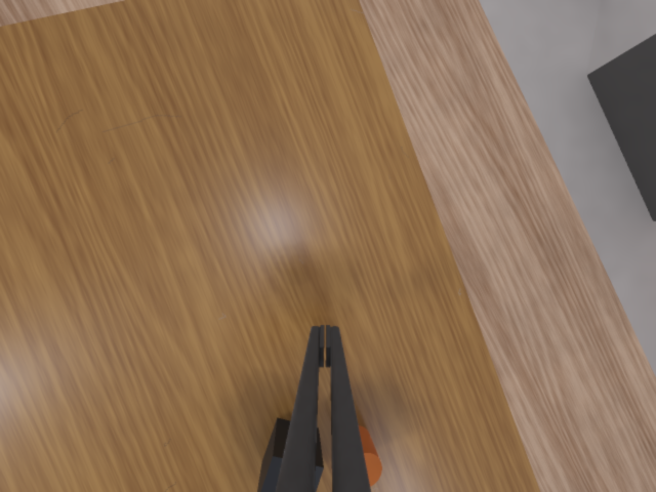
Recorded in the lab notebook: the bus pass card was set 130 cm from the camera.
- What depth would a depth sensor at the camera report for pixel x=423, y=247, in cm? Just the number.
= 16.5
